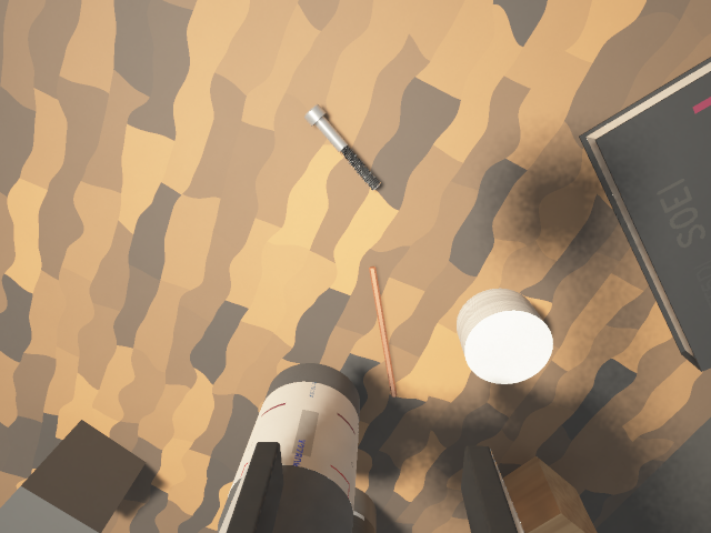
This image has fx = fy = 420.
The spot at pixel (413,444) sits 9.1 inches from the camera.
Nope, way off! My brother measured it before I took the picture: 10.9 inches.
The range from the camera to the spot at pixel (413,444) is 10.9 inches.
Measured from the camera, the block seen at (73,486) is 10 inches away.
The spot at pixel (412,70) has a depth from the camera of 7.6 inches.
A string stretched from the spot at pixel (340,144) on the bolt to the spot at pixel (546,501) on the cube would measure 9.2 inches.
